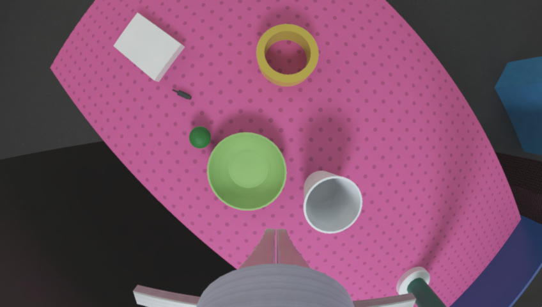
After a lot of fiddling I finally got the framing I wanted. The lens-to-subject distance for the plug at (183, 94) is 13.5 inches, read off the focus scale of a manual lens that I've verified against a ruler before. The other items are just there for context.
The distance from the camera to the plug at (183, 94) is 13.5 inches.
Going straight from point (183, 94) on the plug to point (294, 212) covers 9.6 inches.
